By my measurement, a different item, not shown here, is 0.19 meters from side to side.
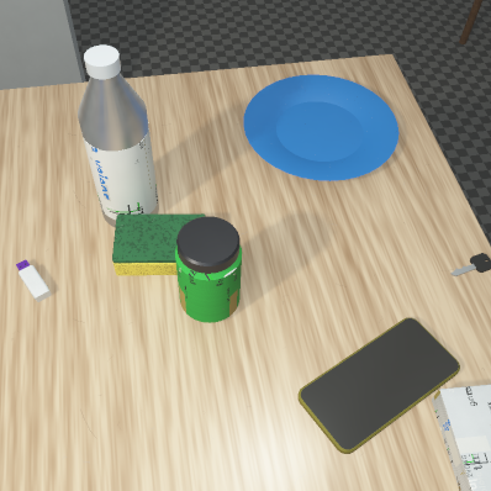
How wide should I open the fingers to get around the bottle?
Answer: 0.06 meters
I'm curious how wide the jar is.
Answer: 0.06 meters
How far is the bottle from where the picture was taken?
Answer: 0.54 meters
